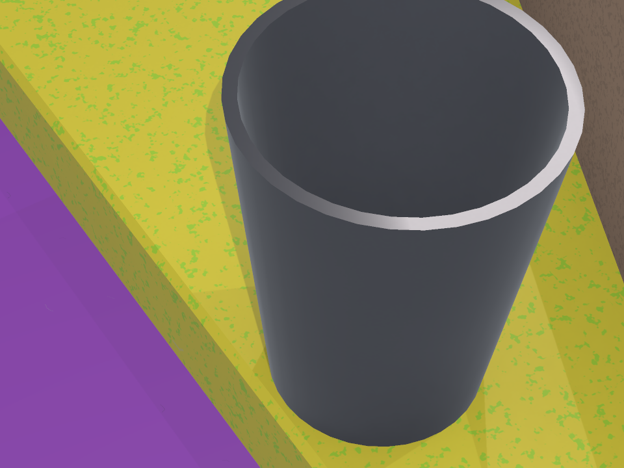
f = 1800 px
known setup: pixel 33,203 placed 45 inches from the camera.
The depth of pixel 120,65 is 16.6 inches.
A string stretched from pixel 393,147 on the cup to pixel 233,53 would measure 2 inches.
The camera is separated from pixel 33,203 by 45 inches.
